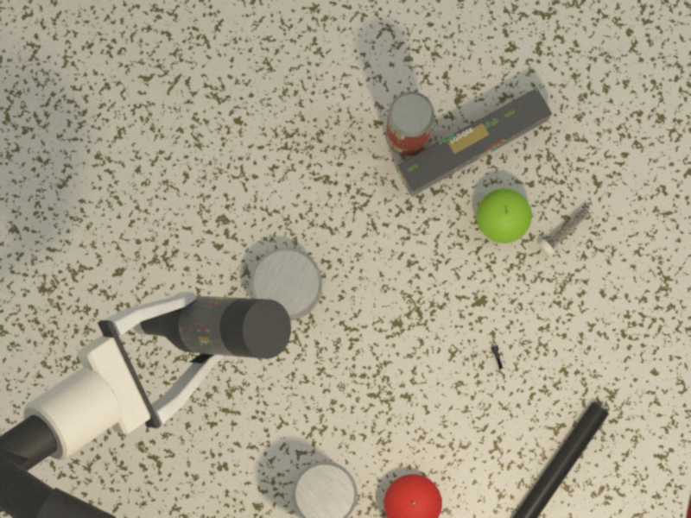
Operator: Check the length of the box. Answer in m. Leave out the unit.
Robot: 0.2
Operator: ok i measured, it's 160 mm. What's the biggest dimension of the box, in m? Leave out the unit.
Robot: 0.16
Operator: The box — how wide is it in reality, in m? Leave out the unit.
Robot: 0.03
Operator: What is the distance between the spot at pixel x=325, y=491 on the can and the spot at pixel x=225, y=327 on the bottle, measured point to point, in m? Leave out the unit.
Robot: 0.27
